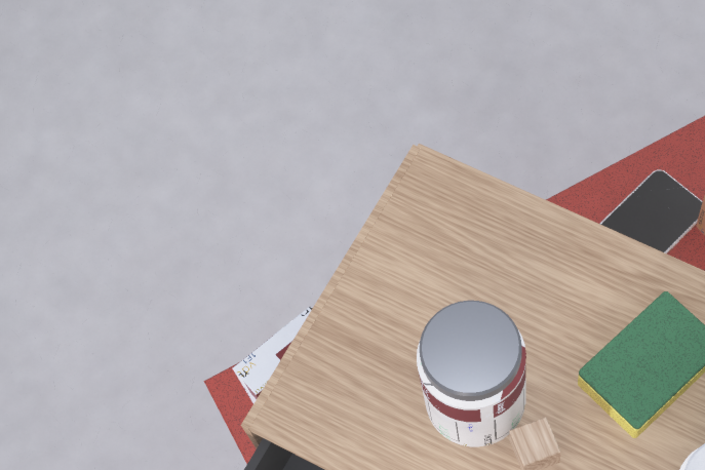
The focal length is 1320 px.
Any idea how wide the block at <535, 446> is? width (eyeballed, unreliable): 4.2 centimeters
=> It measures about 3.3 centimeters.
